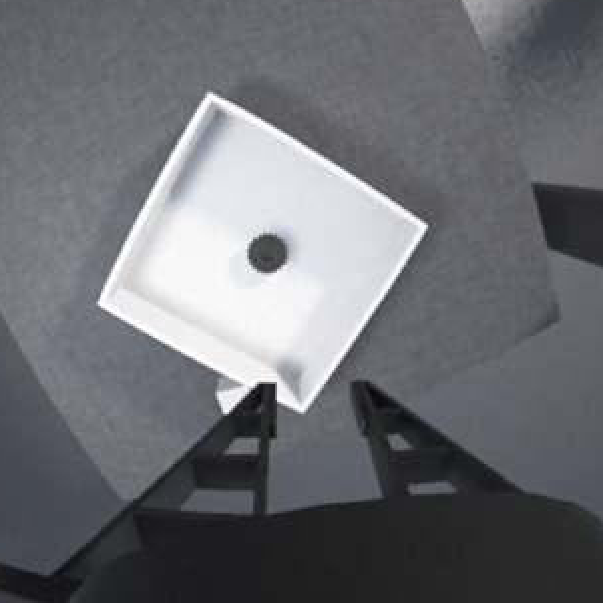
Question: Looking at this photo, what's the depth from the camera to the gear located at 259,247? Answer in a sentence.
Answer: The gear located at 259,247 is at a depth of 332 mm.

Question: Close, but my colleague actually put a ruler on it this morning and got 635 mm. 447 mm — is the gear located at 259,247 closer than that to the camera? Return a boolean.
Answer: false

